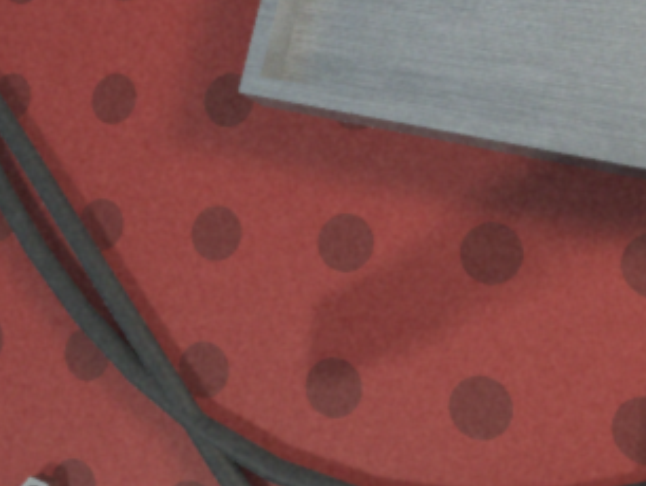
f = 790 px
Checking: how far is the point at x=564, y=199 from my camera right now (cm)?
17.7

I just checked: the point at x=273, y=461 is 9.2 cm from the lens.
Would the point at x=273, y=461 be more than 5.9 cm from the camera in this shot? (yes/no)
Yes

